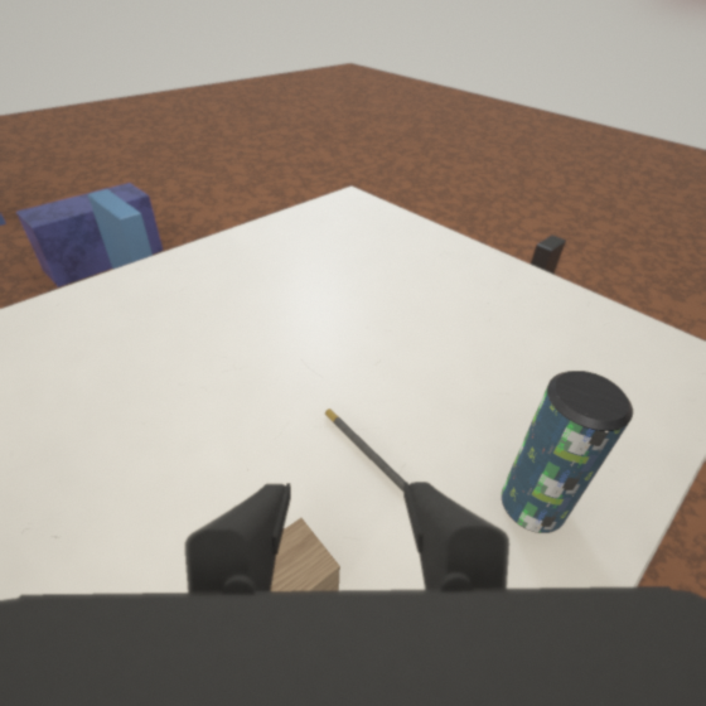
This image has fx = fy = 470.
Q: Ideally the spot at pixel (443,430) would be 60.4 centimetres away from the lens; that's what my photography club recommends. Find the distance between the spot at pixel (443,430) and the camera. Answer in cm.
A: 45 centimetres
